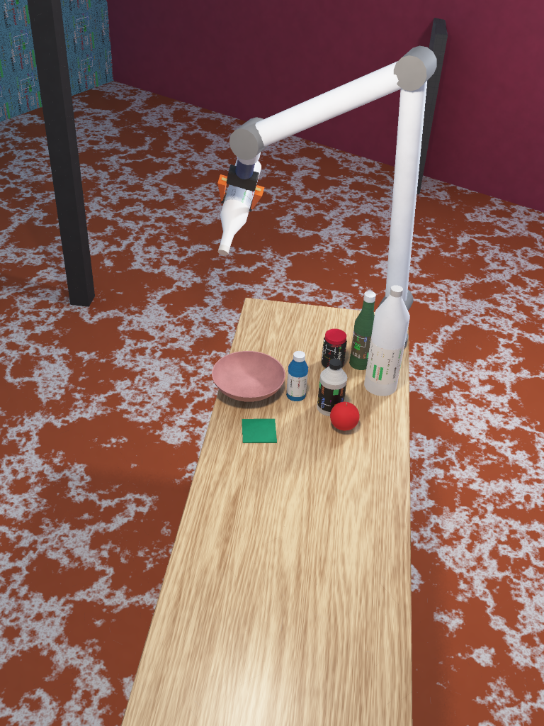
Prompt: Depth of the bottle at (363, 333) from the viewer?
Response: Roughly 207 cm from the viewpoint.

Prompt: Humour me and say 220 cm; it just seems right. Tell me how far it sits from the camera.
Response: I'd estimate 207 cm.

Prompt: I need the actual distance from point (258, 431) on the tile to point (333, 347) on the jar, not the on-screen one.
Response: They're about 33 cm apart.

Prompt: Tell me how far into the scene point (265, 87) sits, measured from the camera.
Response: 490 cm from the camera.

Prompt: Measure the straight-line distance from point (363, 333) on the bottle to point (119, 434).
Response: They're about 110 cm apart.

